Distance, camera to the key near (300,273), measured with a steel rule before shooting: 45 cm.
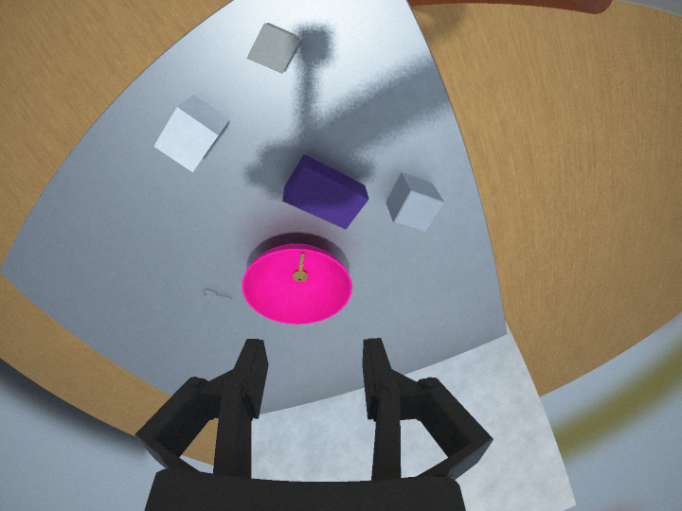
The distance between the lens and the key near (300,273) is 45 cm.
